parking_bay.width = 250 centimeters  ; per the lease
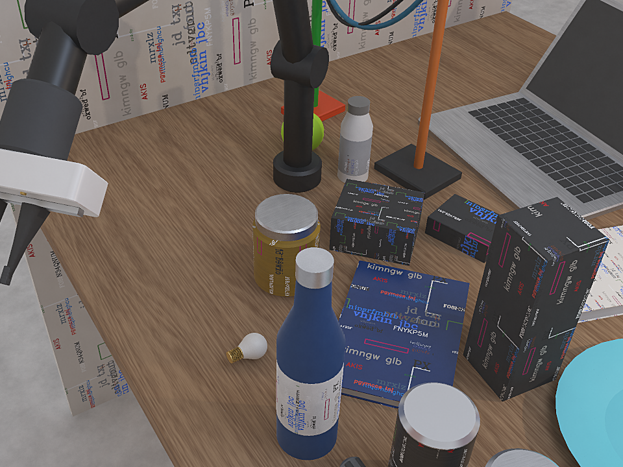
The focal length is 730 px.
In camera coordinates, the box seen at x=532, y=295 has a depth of 67 centimeters.
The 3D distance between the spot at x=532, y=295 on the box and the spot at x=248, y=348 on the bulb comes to 29 centimeters.
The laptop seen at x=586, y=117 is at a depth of 114 centimeters.
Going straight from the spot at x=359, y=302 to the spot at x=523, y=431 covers 22 centimeters.
